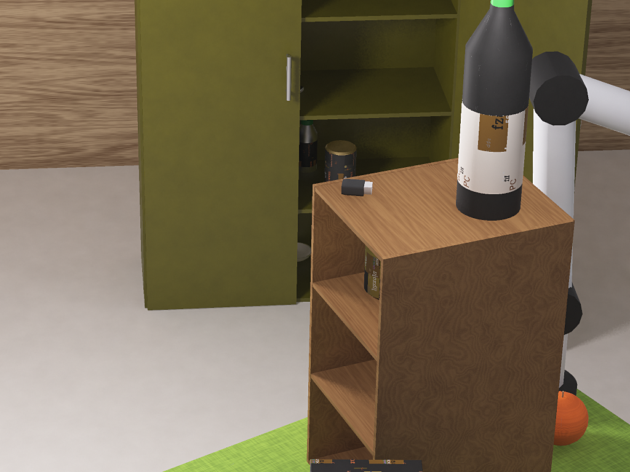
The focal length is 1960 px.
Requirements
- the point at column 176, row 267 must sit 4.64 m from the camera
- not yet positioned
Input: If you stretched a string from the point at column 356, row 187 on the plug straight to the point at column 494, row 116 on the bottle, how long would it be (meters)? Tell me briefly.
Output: I get 0.23 m.
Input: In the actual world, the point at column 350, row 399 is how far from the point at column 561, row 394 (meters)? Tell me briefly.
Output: Estimated: 0.37 m.
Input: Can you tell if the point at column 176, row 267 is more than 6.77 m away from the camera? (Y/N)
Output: N
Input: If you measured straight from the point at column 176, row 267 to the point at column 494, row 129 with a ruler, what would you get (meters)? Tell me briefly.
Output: roughly 2.11 m
